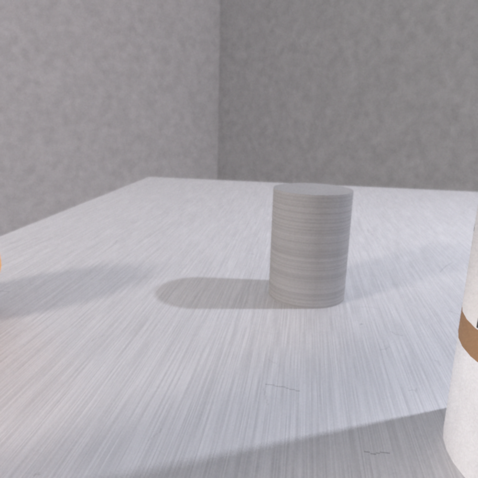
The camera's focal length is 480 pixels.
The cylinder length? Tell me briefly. My estimate is 3.1 in.
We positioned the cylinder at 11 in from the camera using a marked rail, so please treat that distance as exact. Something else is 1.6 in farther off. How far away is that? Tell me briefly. That comes to 12.6 in.
